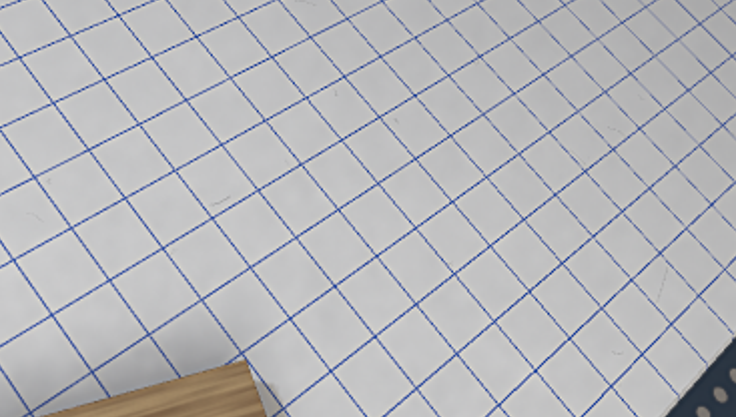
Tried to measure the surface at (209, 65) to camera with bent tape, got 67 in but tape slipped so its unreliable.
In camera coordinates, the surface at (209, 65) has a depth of 10.2 in.
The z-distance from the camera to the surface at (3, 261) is 7.9 in.
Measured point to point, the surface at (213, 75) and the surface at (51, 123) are 2.2 in apart.
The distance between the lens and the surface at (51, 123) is 8.9 in.
